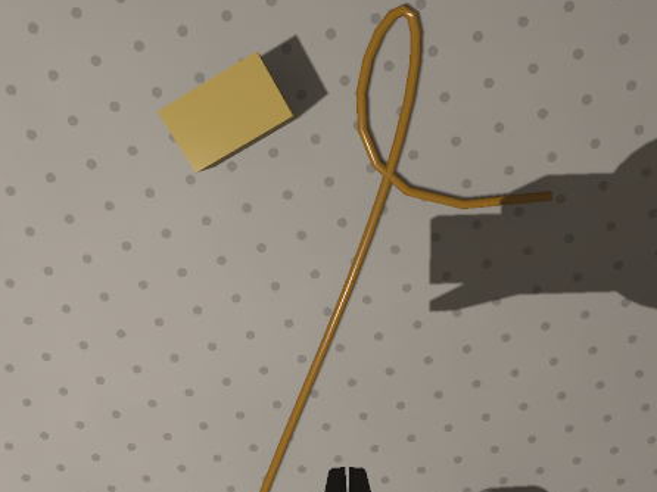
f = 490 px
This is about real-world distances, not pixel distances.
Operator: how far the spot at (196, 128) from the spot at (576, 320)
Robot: 19.9 centimeters.
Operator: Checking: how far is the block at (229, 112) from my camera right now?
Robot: 18.7 centimeters.
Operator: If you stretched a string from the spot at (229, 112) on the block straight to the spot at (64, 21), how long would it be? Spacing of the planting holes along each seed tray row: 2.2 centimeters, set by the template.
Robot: 9 centimeters.
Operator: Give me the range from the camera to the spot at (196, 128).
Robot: 18.9 centimeters.
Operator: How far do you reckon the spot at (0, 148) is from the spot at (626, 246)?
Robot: 29.4 centimeters.
